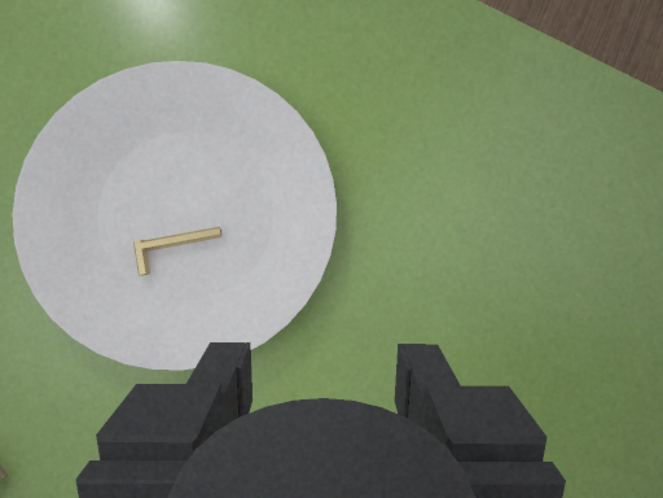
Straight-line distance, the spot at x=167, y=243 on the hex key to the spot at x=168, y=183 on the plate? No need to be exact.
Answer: 5 cm
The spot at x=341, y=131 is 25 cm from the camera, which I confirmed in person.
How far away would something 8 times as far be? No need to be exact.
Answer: 200 cm
